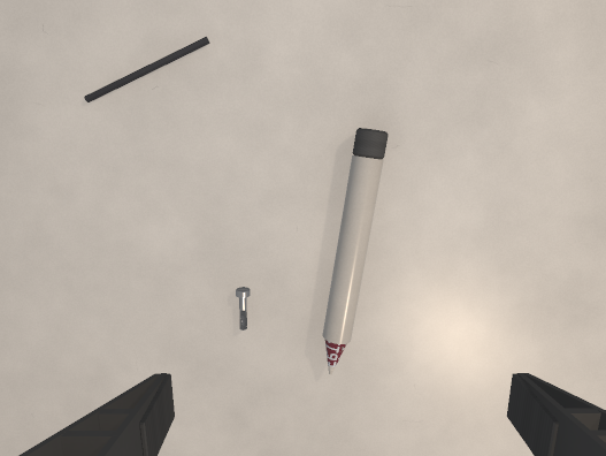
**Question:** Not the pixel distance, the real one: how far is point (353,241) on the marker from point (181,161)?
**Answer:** My estimate is 9.4 centimeters.

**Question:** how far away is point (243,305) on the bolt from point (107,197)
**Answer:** I get 8.8 centimeters.

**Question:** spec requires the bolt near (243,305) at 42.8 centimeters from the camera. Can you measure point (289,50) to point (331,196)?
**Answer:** Close to 7.2 centimeters.

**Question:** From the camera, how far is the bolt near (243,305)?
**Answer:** About 21 centimeters from the camera.

